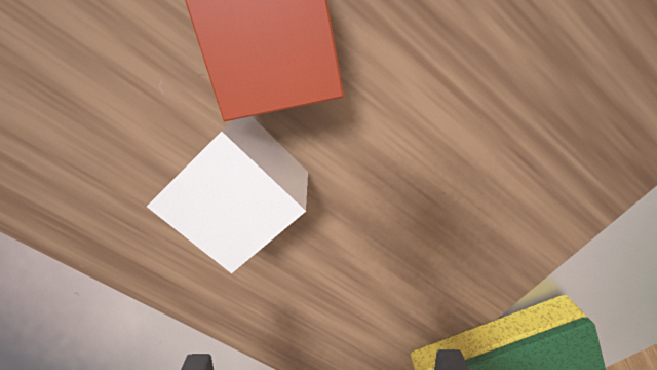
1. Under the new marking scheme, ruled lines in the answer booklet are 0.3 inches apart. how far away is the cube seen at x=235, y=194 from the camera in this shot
5.2 inches.
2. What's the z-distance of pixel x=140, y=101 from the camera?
6.2 inches.
